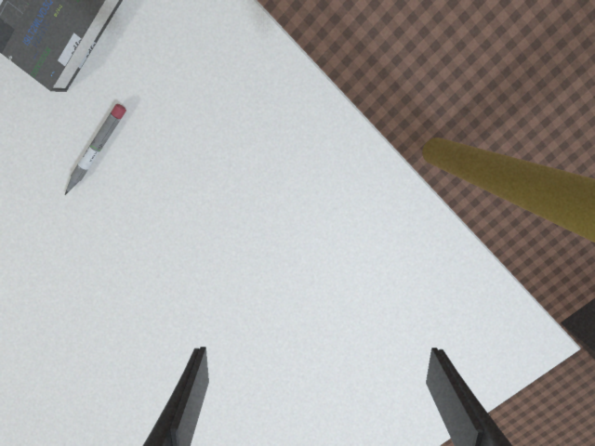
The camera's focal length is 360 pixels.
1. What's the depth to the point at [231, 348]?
Estimated at 406 mm.
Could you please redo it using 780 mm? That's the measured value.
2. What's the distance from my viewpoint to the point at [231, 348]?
780 mm.
